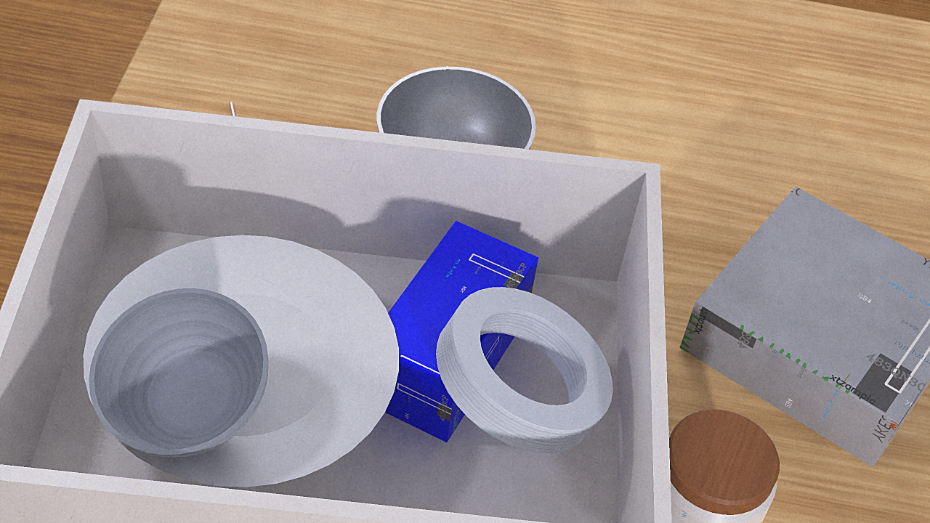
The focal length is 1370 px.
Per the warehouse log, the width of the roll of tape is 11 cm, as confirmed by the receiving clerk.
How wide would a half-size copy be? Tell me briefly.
Going by the figure you gave, it's 5.5 cm.
